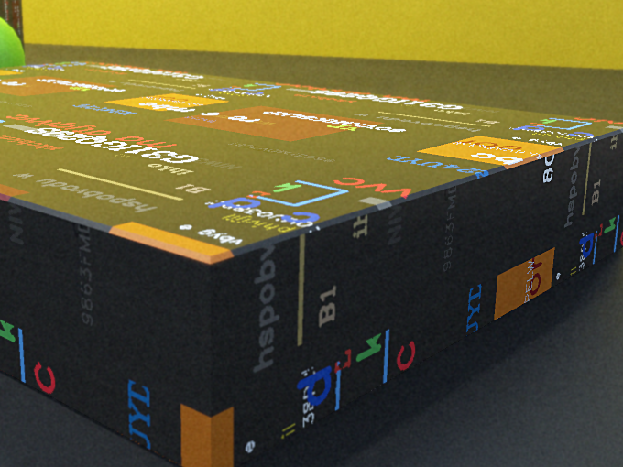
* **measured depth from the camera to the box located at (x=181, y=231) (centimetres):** 13.8
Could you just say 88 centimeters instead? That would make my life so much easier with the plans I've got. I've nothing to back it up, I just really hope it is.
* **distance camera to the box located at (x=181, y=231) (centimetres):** 13.8
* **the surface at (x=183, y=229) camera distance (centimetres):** 13.9
